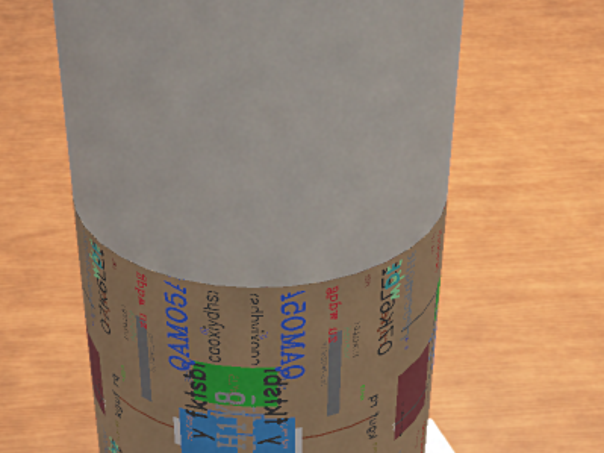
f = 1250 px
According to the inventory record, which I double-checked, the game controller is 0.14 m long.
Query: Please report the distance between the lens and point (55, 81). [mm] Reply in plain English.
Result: About 2538 mm from the camera.
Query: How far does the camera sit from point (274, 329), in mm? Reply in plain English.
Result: Point (274, 329) sits about 265 mm away.
